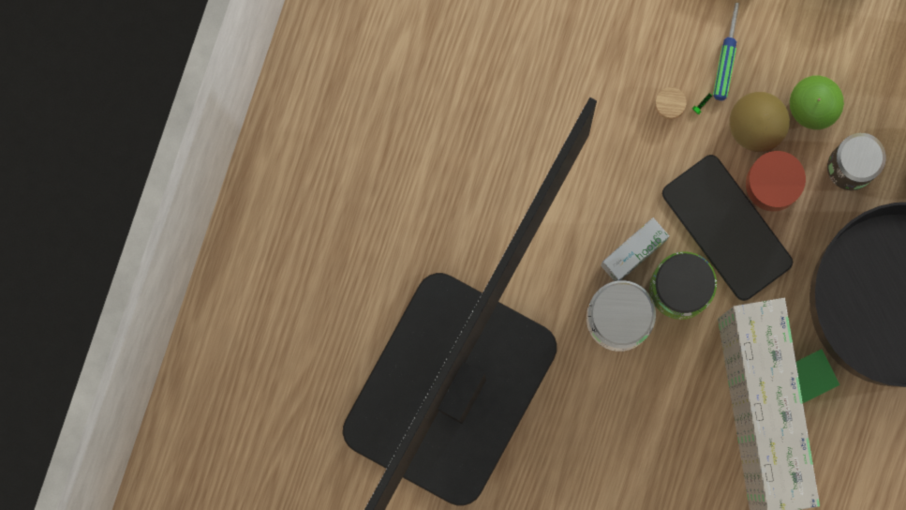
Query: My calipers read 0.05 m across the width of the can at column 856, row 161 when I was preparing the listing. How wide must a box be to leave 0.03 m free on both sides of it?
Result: Going by the figure you gave, it's 0.11 m.
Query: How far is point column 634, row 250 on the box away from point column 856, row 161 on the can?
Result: I get 0.26 m.
